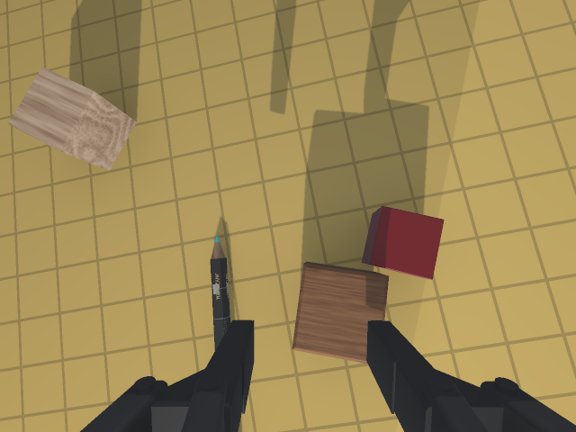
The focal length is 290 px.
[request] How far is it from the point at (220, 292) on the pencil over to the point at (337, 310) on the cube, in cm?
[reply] Measured in 3D, the distance from the point at (220, 292) on the pencil to the point at (337, 310) on the cube is 6.6 cm.
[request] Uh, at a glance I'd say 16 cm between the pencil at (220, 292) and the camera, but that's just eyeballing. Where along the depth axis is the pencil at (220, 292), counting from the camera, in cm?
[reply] The camera is separated from the pencil at (220, 292) by 15.2 cm.
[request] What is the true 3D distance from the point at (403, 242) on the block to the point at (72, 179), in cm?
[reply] The vector from the point at (403, 242) on the block to the point at (72, 179) has a length of 19.6 cm.
